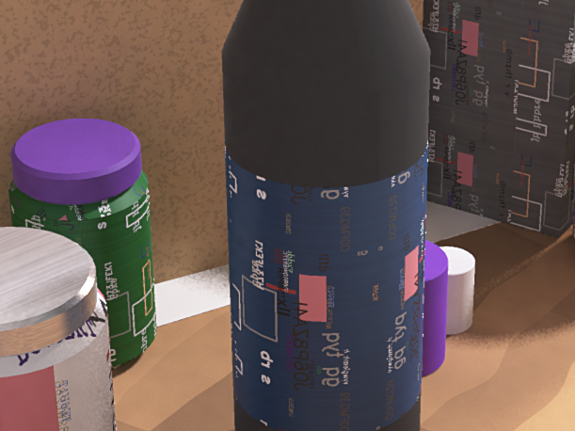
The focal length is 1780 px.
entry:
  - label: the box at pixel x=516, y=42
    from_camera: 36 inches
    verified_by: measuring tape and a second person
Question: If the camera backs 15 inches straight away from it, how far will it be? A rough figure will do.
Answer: 51 inches

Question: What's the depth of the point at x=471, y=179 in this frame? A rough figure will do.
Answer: approximately 38 inches

